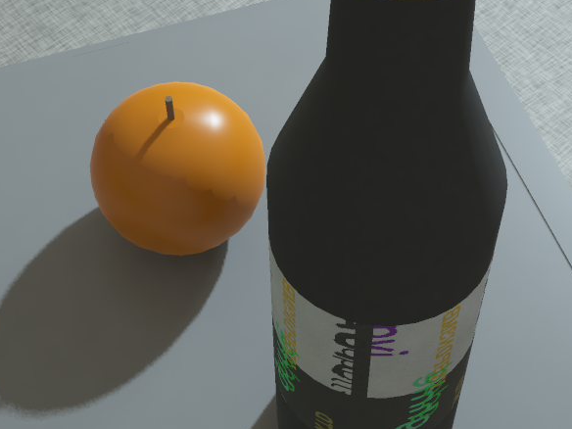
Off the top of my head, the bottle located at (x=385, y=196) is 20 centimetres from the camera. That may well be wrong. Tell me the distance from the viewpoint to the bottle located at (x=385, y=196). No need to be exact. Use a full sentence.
The camera is separated from the bottle located at (x=385, y=196) by 27 centimetres.

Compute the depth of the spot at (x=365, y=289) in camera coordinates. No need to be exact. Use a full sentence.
Measured from the camera, the spot at (x=365, y=289) is 28 centimetres away.

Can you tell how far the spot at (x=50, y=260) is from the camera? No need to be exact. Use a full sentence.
The camera is separated from the spot at (x=50, y=260) by 45 centimetres.

